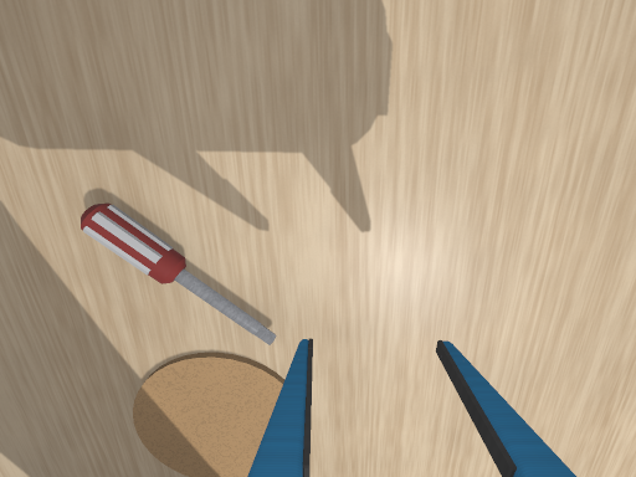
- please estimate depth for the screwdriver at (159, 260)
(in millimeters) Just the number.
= 127
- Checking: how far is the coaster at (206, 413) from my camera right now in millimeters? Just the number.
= 170
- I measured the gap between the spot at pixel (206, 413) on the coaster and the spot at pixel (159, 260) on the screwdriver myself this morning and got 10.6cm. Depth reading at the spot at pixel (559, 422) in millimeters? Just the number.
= 180
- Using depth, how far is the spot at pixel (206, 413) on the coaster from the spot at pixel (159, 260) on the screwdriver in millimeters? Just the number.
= 106
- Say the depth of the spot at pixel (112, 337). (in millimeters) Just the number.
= 161
